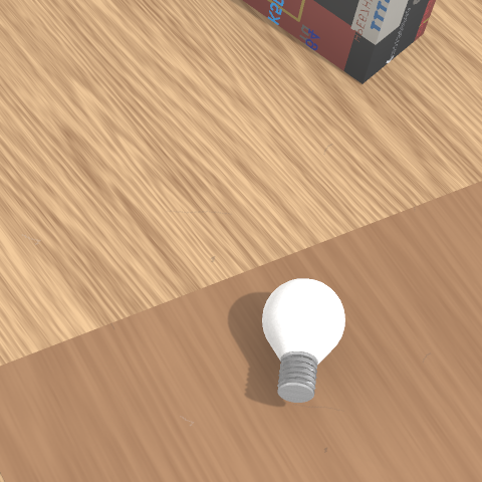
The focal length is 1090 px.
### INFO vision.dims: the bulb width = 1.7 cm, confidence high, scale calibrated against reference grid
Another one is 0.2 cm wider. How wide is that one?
1.9 cm

